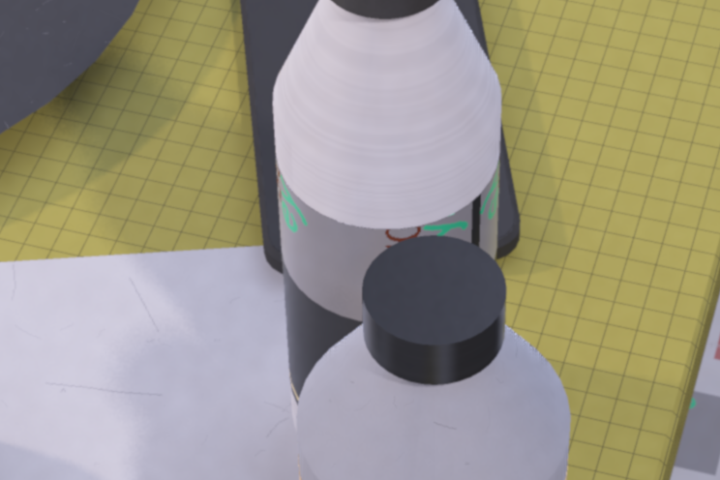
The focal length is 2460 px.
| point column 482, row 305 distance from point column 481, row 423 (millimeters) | 27 |
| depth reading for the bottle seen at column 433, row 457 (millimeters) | 517 |
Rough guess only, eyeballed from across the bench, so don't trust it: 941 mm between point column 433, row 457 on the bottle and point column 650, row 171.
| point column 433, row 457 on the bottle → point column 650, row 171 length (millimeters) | 230 |
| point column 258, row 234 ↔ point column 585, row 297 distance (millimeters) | 96 |
